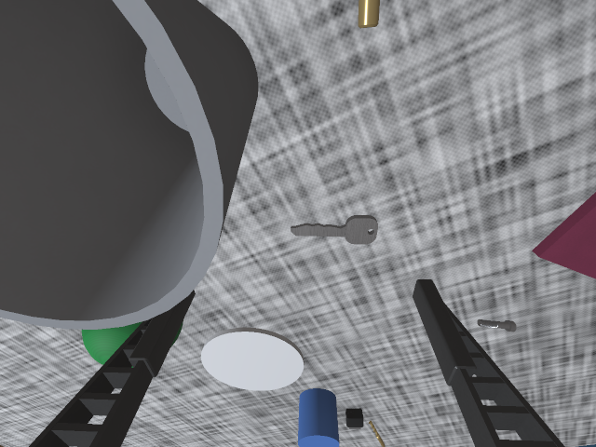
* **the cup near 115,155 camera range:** 4.1 in.
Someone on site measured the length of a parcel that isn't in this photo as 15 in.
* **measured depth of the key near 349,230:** 6.6 in.
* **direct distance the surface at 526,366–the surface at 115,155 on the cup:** 13 in.
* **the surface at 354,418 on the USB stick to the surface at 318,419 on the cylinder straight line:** 2.2 in.
